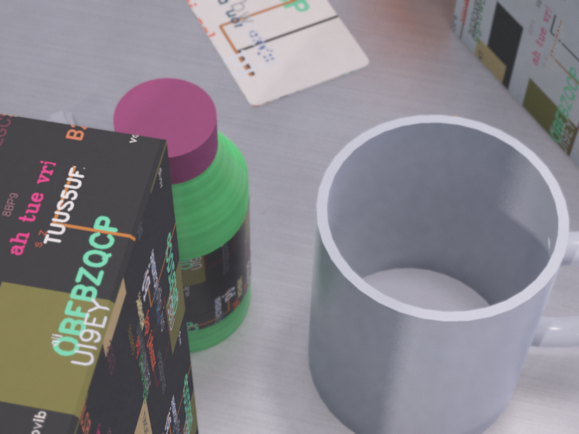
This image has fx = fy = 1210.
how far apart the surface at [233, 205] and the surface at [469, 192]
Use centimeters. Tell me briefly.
Around 8 cm, point to point.
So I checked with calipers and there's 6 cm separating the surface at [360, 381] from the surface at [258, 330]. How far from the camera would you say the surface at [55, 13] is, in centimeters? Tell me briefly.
The depth is 49 cm.
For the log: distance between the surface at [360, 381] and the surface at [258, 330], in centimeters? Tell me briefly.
I get 6 cm.
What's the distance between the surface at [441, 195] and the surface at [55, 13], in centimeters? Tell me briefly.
It comes to 20 cm.
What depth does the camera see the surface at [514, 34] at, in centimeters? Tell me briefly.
45 cm from the camera.
